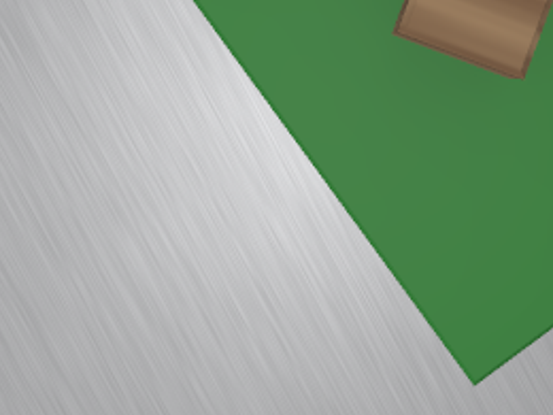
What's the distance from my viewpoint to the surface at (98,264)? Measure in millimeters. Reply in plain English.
Estimated at 304 mm.
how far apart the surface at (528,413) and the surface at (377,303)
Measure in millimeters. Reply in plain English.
Looks like 36 mm.
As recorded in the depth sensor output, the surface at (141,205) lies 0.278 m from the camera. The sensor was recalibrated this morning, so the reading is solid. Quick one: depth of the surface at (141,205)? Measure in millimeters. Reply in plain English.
You said it's 278 mm.
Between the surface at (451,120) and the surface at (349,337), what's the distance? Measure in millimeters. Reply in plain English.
48 mm
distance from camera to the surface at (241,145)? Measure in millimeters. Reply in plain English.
277 mm from the camera.
